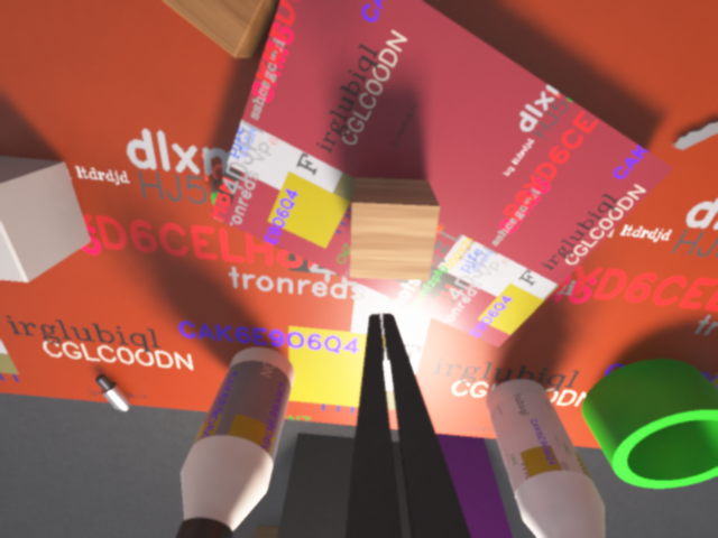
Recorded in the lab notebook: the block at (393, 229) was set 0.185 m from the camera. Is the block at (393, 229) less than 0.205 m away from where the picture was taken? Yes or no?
Yes.

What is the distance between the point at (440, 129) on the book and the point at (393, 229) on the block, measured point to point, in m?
0.066 m.

